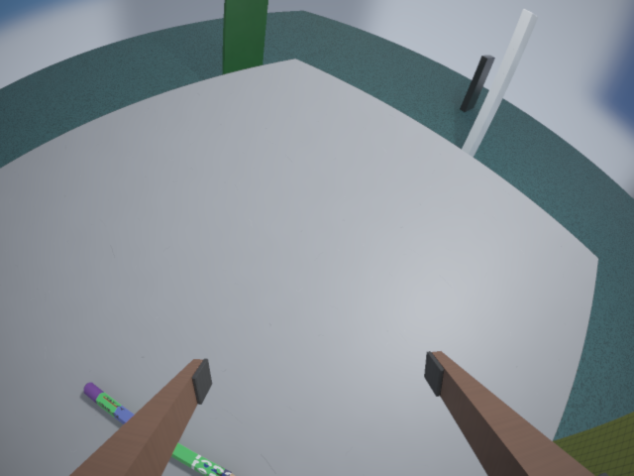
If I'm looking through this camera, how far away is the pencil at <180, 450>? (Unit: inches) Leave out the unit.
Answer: 5.4
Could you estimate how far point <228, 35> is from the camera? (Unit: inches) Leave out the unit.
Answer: 73.8
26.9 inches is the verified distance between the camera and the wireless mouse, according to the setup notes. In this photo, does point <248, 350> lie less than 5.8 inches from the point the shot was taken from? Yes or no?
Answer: no
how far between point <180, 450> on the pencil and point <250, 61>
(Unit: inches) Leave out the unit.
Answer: 99.7
